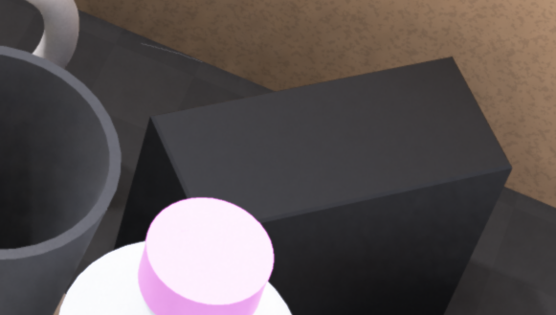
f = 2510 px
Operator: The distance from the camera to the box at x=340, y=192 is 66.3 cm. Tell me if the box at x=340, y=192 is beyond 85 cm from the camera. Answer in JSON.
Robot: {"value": false}
